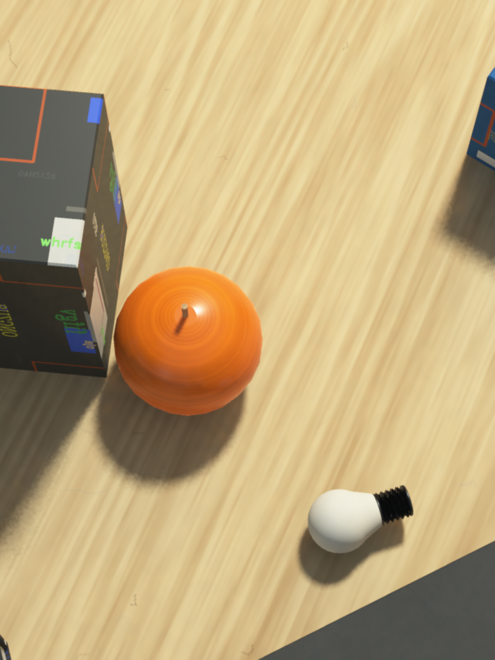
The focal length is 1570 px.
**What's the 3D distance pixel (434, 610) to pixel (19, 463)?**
About 18.7 centimeters.

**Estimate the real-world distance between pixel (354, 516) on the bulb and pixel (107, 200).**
I'd say 16.3 centimeters.

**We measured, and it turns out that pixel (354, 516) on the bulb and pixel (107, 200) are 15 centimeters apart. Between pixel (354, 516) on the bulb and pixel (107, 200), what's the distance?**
Straight line: 15 centimeters.

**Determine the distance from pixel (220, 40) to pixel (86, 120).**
I get 15.8 centimeters.

